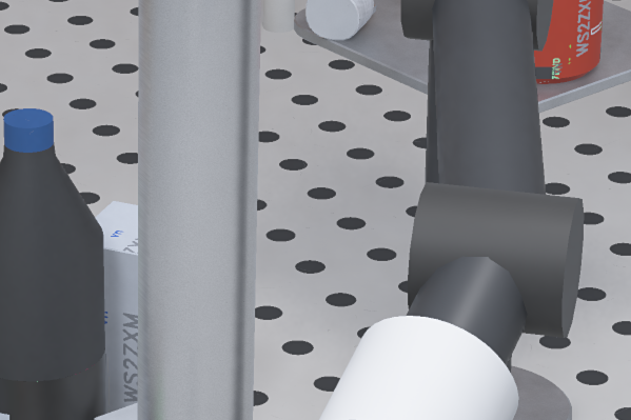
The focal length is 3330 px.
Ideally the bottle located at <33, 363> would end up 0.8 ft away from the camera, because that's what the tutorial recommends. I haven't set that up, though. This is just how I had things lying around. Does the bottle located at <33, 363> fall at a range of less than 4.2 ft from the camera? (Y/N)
N
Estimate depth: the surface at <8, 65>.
9.4 ft
